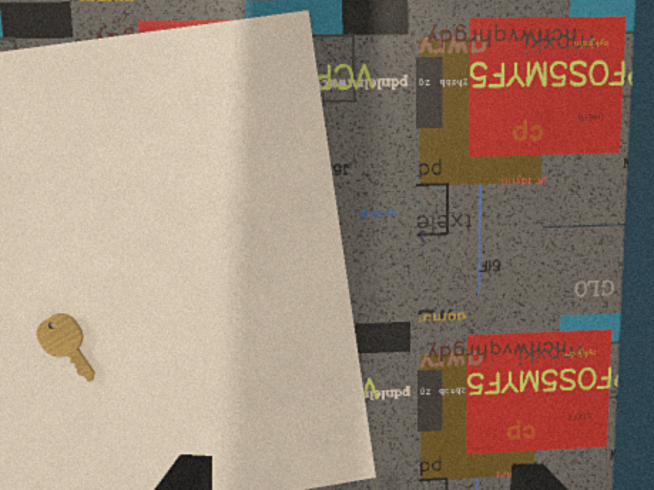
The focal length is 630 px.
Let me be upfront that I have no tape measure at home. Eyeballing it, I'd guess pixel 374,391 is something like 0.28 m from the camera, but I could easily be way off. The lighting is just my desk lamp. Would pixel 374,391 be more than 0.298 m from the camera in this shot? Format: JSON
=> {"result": true}
